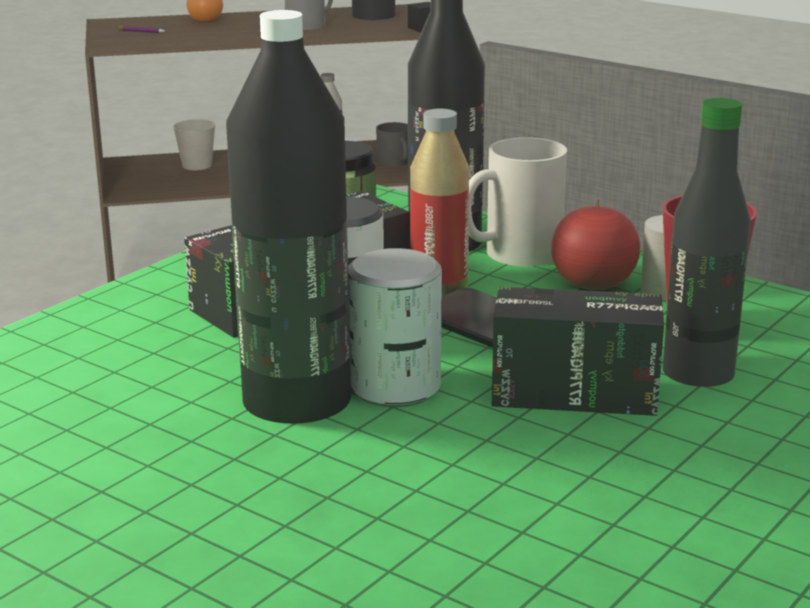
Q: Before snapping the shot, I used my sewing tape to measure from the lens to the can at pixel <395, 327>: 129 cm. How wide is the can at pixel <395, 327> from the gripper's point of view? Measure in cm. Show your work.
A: Depth: about 129.0 cm (your figure)
Opposite edges: (349, 327), (441, 327)
Size in the image = 441 - 349 = 92 px
Focal length: about 1400 px
True size = depth * size in the image / focal length = 129.0 * 92 / 1400 = 8.5 cm
